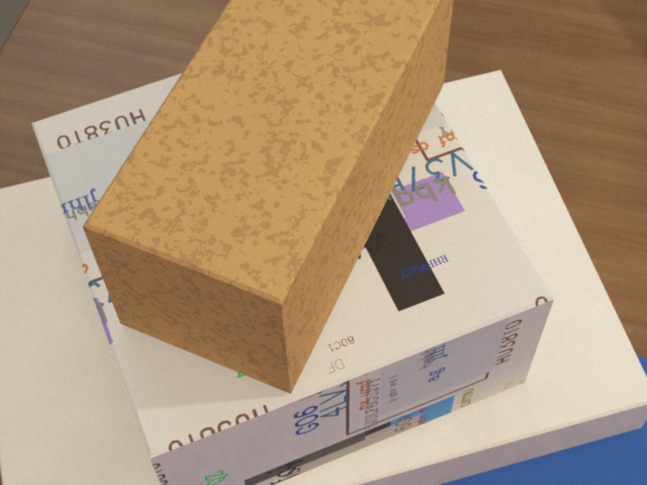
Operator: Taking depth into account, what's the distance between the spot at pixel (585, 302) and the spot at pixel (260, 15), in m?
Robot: 0.136
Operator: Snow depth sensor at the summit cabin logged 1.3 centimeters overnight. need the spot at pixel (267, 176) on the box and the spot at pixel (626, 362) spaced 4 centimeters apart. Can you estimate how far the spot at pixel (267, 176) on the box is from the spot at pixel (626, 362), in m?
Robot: 0.139
